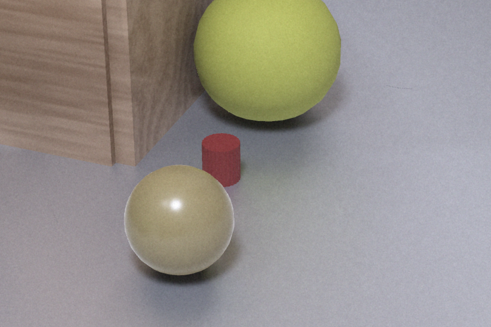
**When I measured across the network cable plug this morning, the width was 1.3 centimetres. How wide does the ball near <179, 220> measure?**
3.9 centimetres.

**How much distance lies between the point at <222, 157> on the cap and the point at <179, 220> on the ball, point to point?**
7.6 centimetres.

